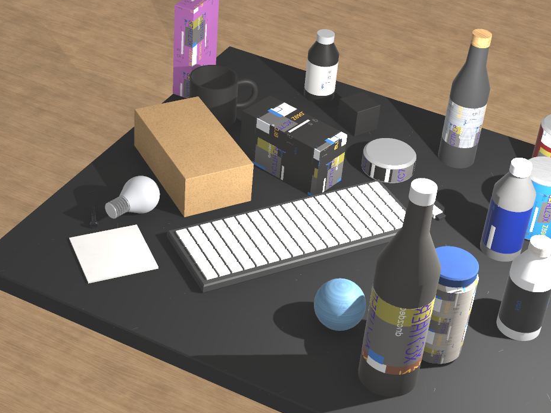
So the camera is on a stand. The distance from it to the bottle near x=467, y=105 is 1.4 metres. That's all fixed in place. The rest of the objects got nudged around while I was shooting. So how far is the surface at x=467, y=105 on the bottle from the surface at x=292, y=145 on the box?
Going straight from the surface at x=467, y=105 on the bottle to the surface at x=292, y=145 on the box covers 0.23 metres.
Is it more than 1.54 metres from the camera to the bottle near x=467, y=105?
no
